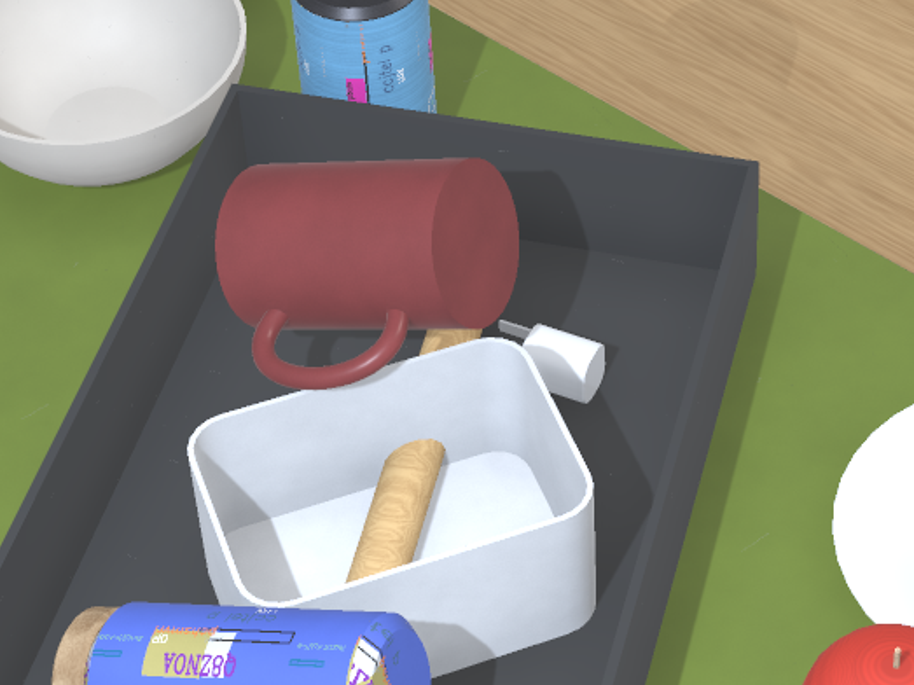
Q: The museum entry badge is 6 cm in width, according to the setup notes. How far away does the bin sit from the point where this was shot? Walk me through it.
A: Real span: about 16.3 cm
Endpoints: (212, 579), (587, 469)
Span in pixels = sqrt((587 - 212)^2 + (579 - 469)^2) = 391 px
Focal length: about 2790 px
Distance = focal length * real span / span in pixels = 2790 * 16.3 / 391 = 116.3 cm
